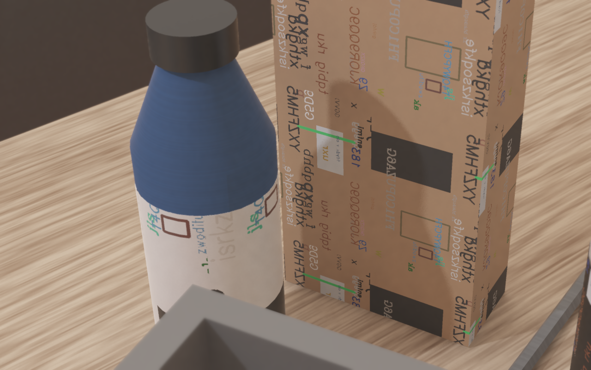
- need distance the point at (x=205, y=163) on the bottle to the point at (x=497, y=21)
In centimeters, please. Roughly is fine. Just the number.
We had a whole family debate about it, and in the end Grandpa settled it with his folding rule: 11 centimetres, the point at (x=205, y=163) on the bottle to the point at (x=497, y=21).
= 11
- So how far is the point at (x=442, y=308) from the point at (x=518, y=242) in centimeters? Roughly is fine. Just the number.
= 8
